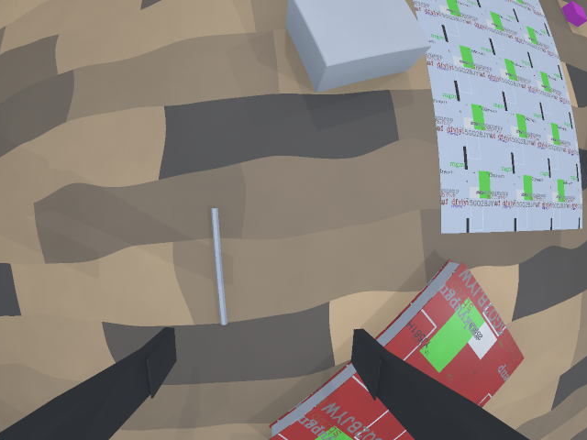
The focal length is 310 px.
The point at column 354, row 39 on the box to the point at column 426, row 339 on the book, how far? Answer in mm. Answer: 211mm
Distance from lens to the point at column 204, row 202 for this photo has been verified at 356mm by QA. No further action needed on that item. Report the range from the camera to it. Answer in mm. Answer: 356mm
